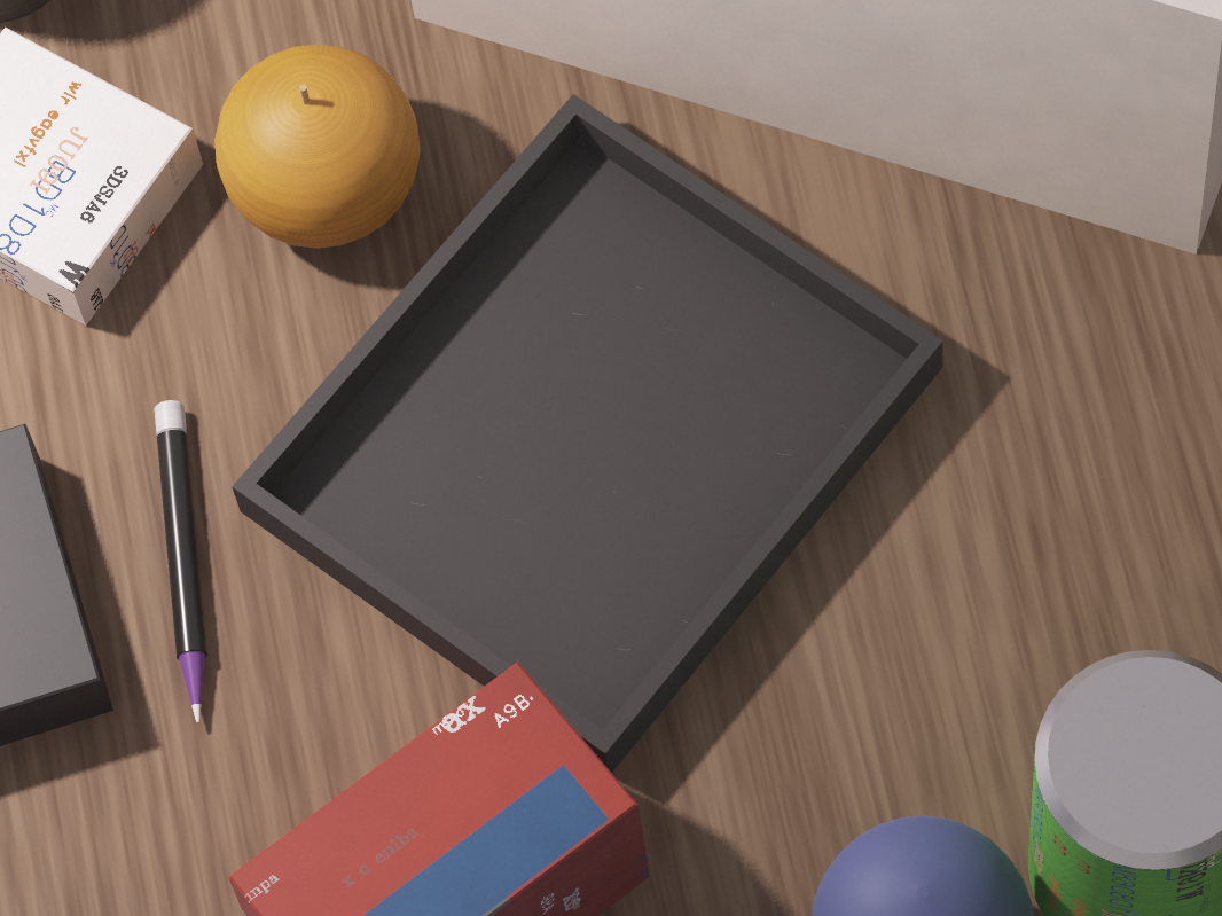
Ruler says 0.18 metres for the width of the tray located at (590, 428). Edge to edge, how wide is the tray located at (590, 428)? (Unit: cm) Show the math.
Physical span = 18.0 cm, as given
So the width is 18.0 cm.
